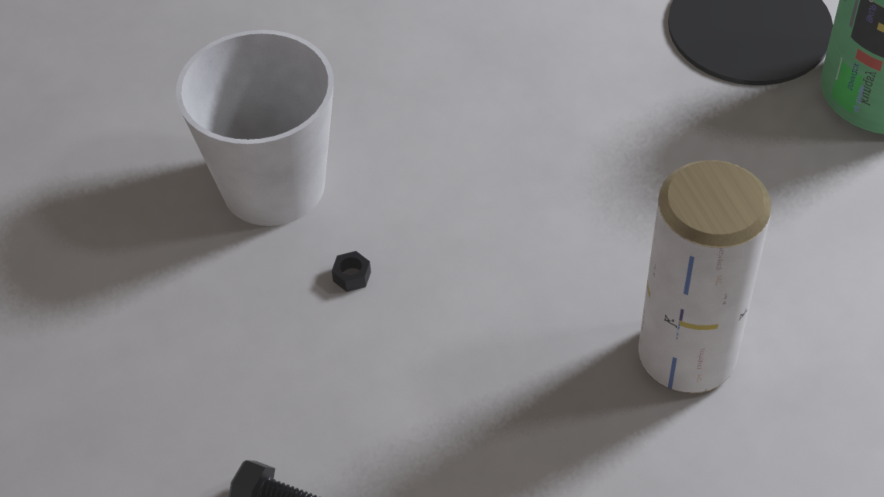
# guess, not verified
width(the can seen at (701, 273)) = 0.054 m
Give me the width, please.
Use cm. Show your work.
Depth: about 73.3 cm
Endpoints: (649, 265), (752, 288)
Span in the image = sqrt((752 - 649)^2 + (288 - 265)^2) = 106 px
Focal length: about 1500 px
True span = depth * span in the image / focal length = 73.3 * 106 / 1500 = 5.2 cm
